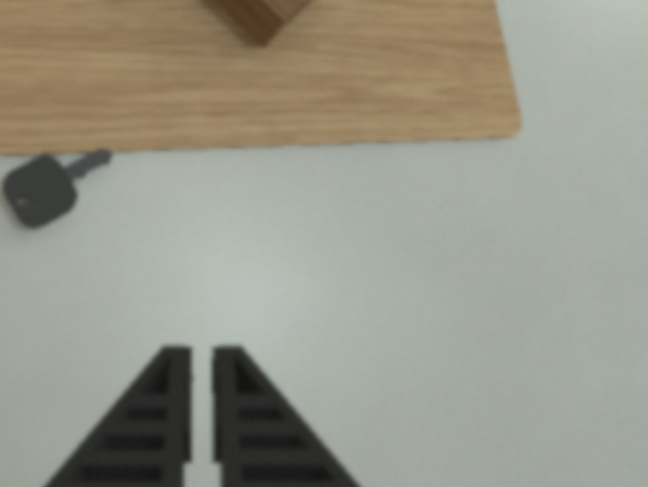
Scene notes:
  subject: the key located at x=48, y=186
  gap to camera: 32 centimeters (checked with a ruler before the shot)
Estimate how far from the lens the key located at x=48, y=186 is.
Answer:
32 centimeters.
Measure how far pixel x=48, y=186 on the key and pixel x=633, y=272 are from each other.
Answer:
31.6 centimeters.
